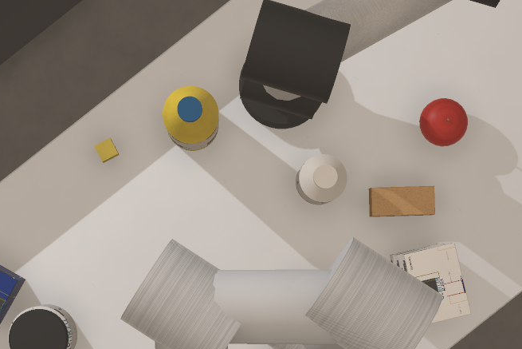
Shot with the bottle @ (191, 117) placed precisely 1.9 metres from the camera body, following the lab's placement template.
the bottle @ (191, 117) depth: 1.9 metres
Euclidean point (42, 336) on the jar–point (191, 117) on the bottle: 0.4 metres
